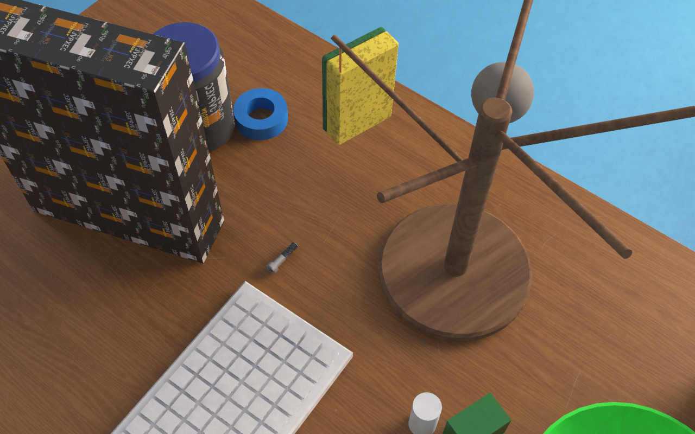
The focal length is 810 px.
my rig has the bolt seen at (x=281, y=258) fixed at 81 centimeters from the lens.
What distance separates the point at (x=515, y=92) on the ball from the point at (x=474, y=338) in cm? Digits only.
23.6
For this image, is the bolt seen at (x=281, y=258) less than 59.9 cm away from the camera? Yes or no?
No
